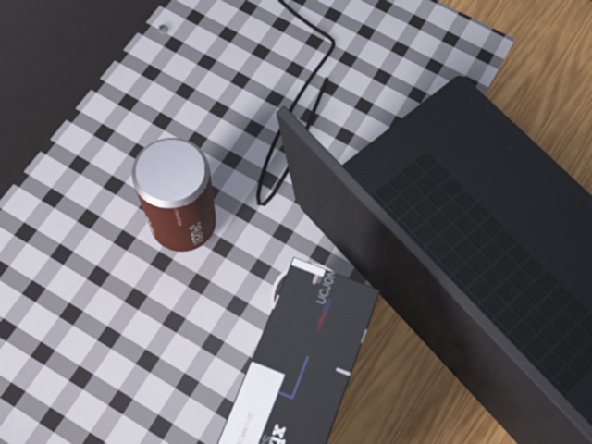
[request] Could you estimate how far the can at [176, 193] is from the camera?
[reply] about 60 centimetres
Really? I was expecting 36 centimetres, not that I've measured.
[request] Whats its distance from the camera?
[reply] about 60 centimetres
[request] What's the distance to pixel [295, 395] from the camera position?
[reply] about 38 centimetres
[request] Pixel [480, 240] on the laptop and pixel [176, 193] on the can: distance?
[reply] about 31 centimetres
